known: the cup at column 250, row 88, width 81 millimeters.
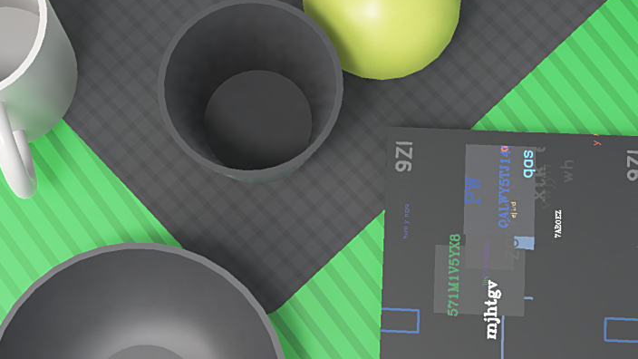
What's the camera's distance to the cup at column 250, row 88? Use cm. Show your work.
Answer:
True span = 8.1 cm (given)
Edges: (168, 46), (332, 128)
Span in the image = sqrt((332 - 168)^2 + (128 - 46)^2) = 183 px
Focal length: about 2030 px
Depth = focal length * true span / span in the image = 2030 * 8.1 / 183 = 89.9 cm
